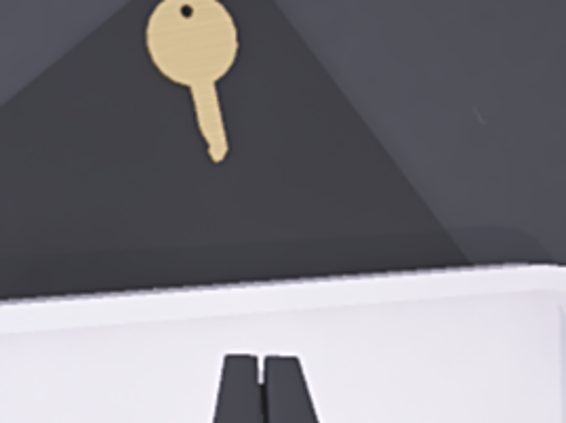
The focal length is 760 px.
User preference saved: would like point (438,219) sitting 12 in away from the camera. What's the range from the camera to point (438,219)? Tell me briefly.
The camera sees point (438,219) at a depth of 10.1 in.
